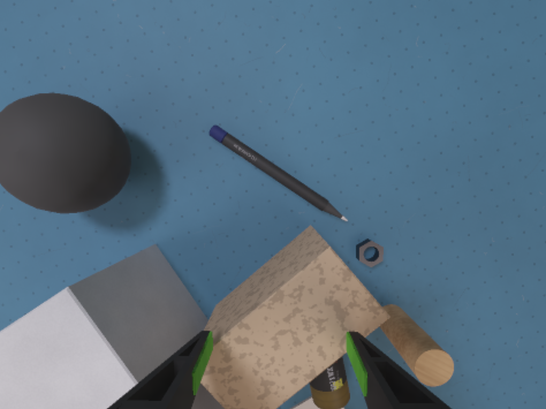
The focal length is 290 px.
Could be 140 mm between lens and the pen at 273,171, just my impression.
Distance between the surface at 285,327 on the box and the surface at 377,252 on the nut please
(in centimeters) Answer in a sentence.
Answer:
Between the surface at 285,327 on the box and the surface at 377,252 on the nut, the distance is 9.7 centimetres.
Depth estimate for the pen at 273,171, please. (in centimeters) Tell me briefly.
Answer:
The depth of the pen at 273,171 is 19.2 centimetres.
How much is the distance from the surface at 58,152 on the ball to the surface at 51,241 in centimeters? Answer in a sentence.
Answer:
In the real scene, the surface at 58,152 on the ball and the surface at 51,241 are separated by 10 centimetres, point to point.
